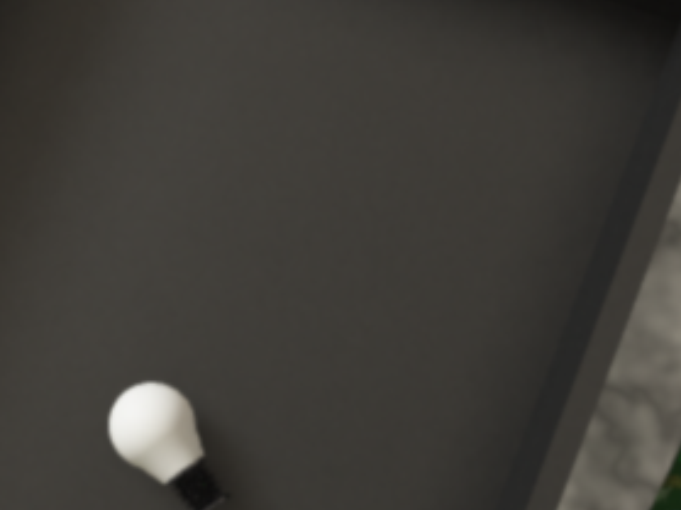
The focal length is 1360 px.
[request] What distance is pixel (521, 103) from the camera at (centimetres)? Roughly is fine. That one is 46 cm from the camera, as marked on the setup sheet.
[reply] 46 cm
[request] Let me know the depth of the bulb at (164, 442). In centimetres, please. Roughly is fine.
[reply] 41 cm
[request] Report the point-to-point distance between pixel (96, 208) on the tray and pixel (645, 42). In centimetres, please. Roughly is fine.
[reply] 19 cm
